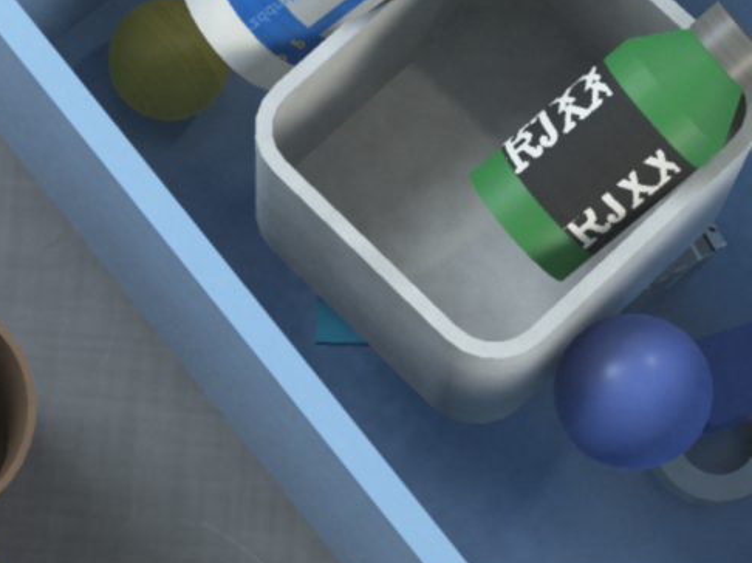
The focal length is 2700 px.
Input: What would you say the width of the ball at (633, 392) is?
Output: ~5.5 cm
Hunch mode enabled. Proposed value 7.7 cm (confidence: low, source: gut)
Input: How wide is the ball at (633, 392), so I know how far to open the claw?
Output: ~5.5 cm
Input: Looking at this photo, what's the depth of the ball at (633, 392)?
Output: ~94.9 cm
